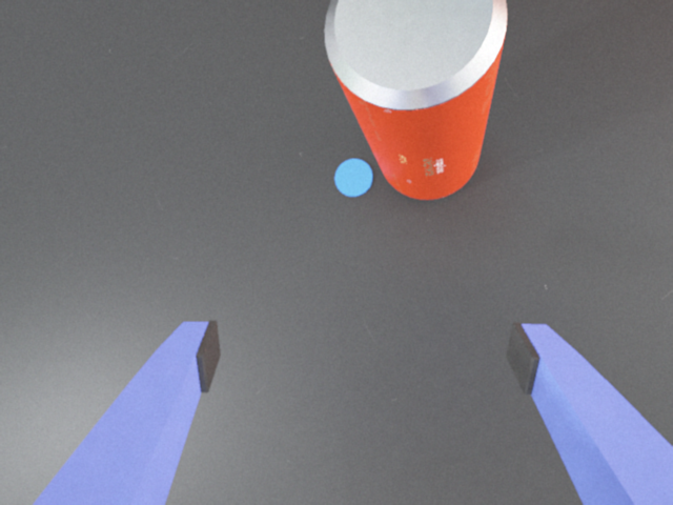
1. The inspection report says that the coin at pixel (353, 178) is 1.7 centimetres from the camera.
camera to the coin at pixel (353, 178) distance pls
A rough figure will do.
I think there's been a mix-up: it looks like 28 centimetres, not 1.7 centimetres.
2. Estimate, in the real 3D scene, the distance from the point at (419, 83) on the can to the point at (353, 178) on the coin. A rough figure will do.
14 centimetres
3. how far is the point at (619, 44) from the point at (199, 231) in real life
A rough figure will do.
25 centimetres
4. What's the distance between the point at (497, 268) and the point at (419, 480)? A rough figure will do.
12 centimetres
